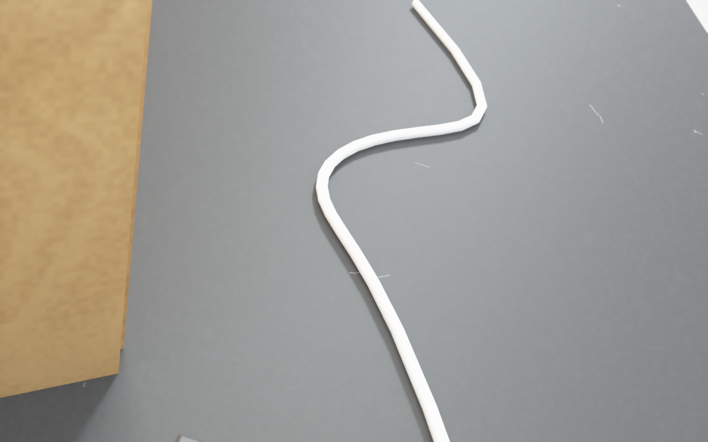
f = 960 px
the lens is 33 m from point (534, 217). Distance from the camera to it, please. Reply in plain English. I think there's been a mix-up: it looks like 33.4 centimetres, not 33 m.
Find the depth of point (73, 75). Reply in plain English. 18.3 centimetres or so.
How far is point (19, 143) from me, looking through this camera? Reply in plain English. The depth is 18.7 centimetres.
